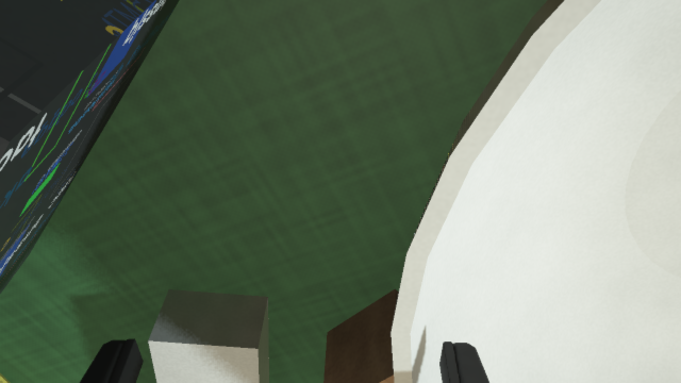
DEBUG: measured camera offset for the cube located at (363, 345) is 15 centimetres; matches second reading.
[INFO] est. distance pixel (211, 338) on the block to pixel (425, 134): 8 centimetres
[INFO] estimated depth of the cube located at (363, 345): 15 centimetres
